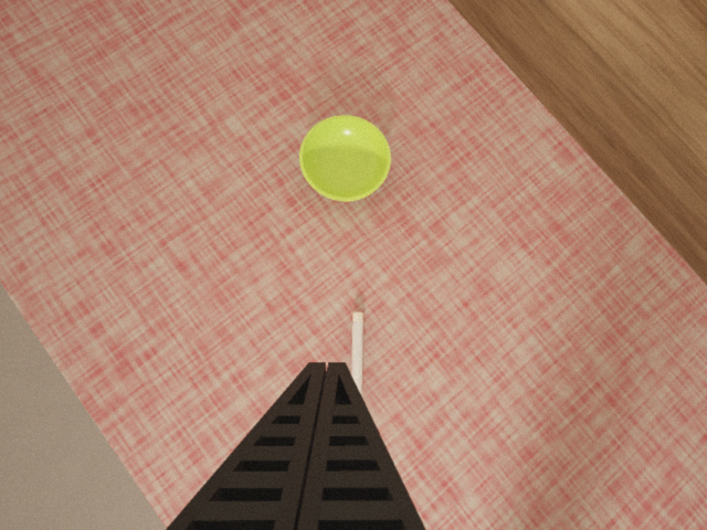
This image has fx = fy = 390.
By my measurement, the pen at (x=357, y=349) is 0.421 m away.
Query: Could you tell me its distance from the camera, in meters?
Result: 0.421 m
